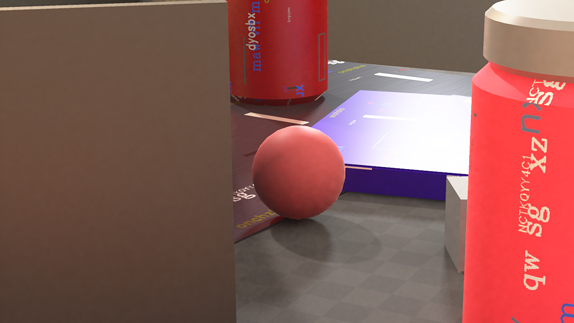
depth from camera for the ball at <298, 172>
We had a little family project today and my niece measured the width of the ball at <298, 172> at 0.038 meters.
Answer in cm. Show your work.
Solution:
Actual size ≈ 3.8 cm (given)
Opposite edges: (265, 204), (331, 139)
Size in pixels = √((331 − 265)² + (204 − 139)²) = 93 px
Focal length ≈ 1000 px
Distance = focal length × actual size ÷ size in pixels = 1000 × 3.8 ÷ 93 = 40.9 cm
